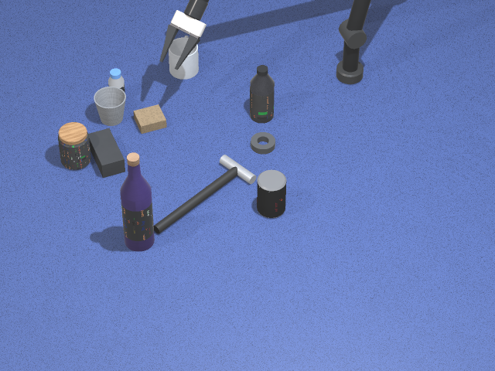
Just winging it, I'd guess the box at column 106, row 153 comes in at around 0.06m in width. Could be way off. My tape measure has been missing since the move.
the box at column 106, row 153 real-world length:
0.13m.
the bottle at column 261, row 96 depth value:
3.87m.
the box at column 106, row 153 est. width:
0.07m.
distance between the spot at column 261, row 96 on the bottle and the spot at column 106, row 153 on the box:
0.44m.
